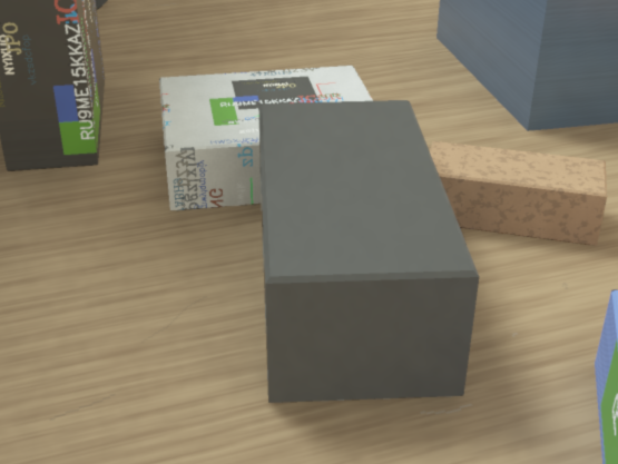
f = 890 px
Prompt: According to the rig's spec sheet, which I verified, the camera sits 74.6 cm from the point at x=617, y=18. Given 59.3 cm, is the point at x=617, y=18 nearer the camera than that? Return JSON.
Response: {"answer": false}

